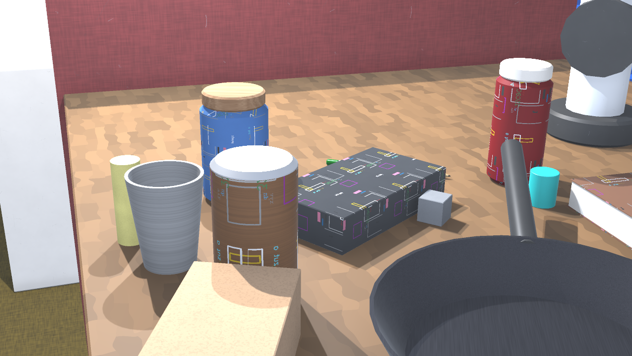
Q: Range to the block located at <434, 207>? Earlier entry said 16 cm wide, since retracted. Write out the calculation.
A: Physical size ≈ 3.4 cm
Opposite edges: (418, 204), (450, 211)
Size in the image = √((450 − 418)² + (211 − 204)²) = 33 px
Focal length ≈ 730 px
Distance = focal length × physical size ÷ size in the image = 730 × 3.4 ÷ 33 = 75.2 cm
